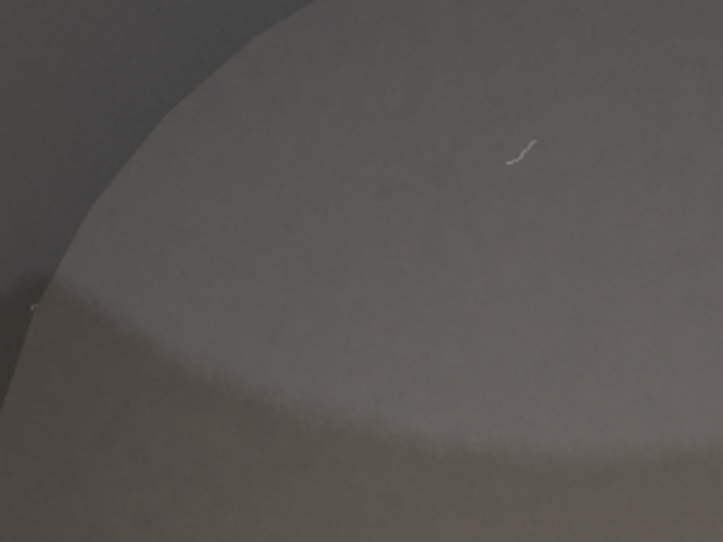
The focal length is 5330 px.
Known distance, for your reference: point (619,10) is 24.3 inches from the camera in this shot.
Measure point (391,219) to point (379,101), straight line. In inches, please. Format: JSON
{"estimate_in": 0.6}

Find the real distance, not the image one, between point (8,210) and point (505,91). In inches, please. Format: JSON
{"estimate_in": 2.7}

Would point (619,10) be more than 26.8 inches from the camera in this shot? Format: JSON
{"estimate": false}

